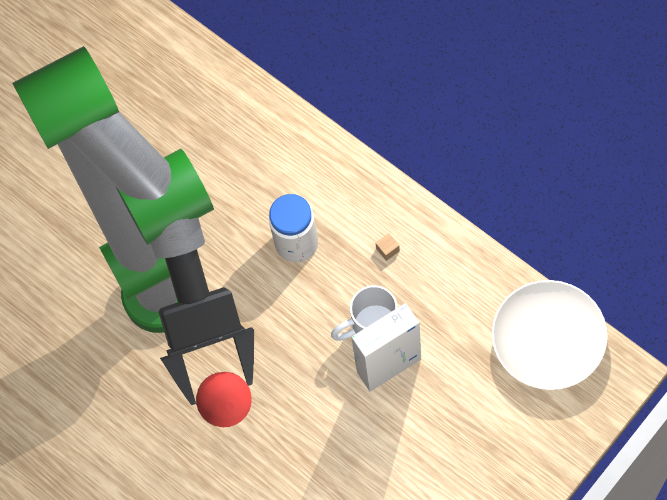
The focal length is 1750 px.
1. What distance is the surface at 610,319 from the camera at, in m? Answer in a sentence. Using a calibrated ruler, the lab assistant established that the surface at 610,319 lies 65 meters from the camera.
About 3.46 meters, going by the photo. Is 65 meters a typo?
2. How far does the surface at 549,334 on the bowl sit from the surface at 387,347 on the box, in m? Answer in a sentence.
My estimate is 0.3 meters.
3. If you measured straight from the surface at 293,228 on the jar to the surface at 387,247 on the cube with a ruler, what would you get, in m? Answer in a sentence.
It's about 0.17 meters.
